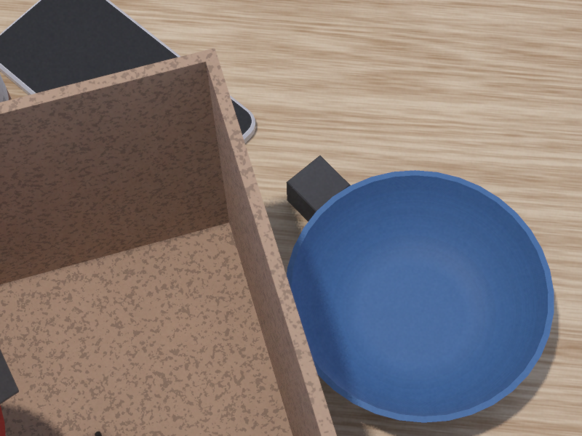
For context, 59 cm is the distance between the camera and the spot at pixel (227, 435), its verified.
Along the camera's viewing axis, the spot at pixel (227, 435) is 59 cm out.
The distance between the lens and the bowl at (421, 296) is 61.9 cm.
